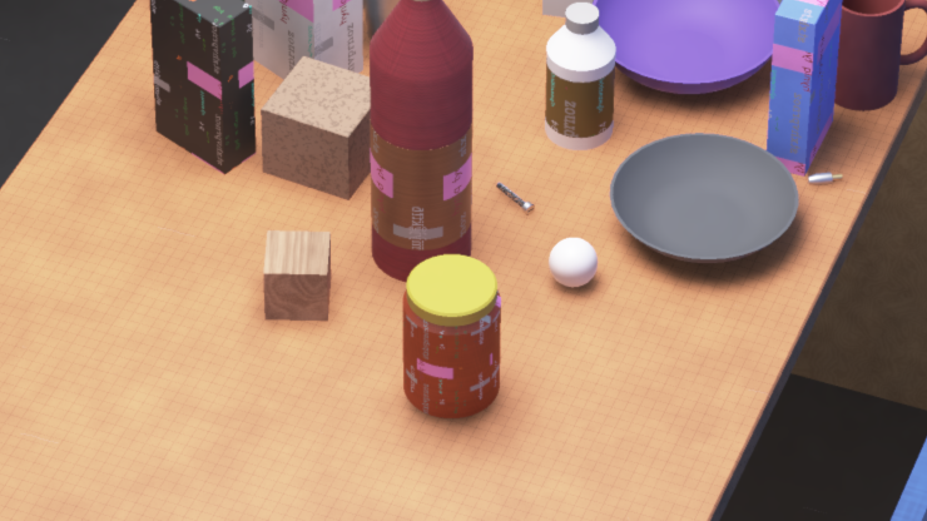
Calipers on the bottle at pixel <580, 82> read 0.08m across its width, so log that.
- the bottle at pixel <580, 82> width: 0.08m
